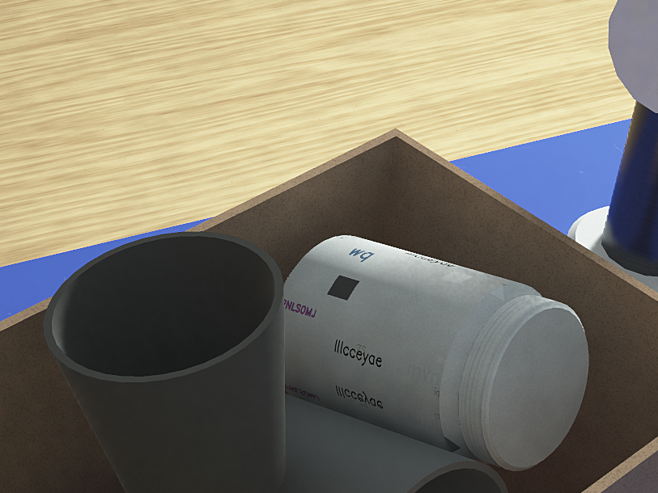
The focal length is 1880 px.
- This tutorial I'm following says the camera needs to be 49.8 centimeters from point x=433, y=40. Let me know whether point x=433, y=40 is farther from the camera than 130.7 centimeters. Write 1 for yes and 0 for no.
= 1
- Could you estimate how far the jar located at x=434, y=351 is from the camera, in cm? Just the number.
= 71
